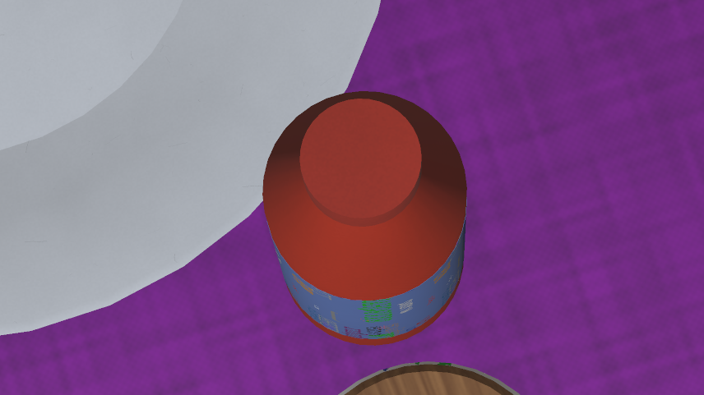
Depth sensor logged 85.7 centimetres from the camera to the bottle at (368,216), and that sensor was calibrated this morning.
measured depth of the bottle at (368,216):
85.7 centimetres.
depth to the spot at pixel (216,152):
100.5 centimetres.
